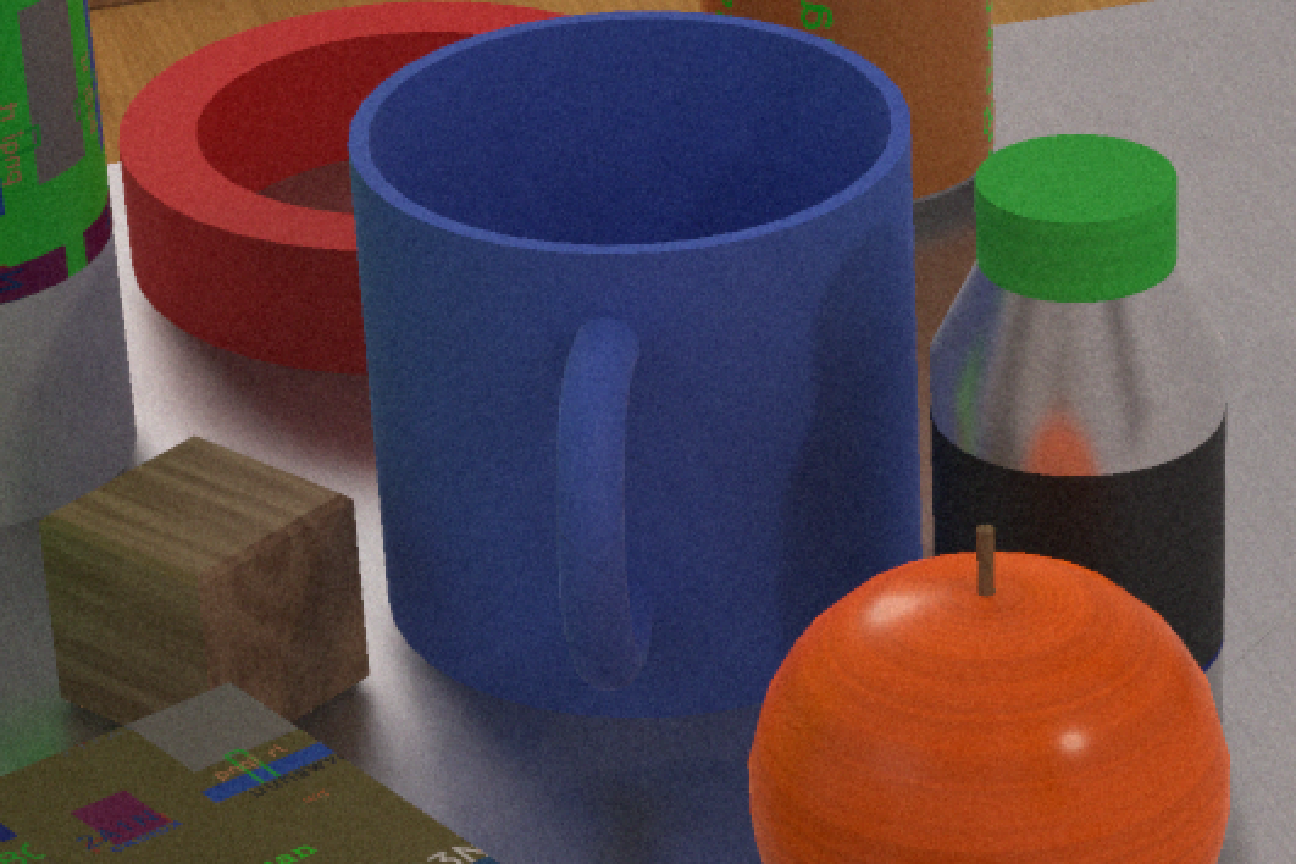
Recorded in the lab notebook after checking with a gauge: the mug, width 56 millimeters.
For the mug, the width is 56 millimeters.
